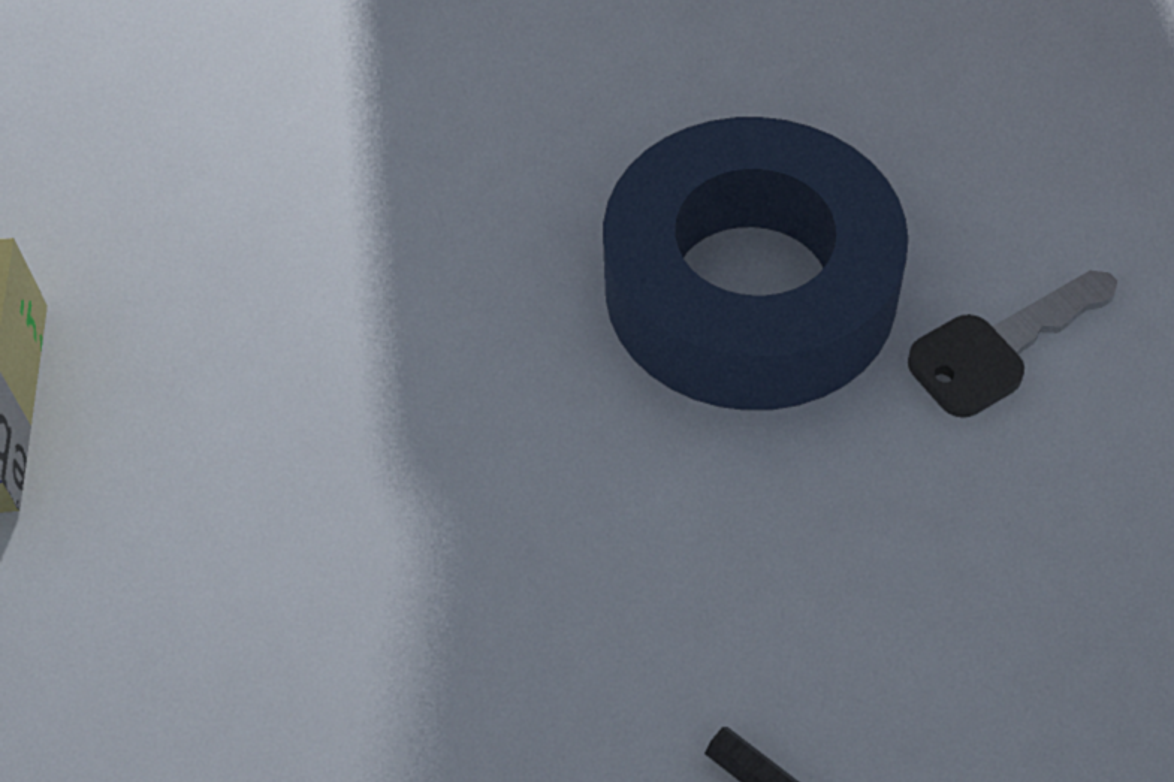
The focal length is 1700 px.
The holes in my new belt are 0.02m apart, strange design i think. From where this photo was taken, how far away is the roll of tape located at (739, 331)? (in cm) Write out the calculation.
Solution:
Physical size ≈ 5.9 cm
Opposite edges: (604, 263), (905, 263)
Size in the image = 905 − 604 = 301 px
Distance from the camera = focal length × physical size ÷ size in the image = 1700 × 5.9 ÷ 301 = 33.3 cm
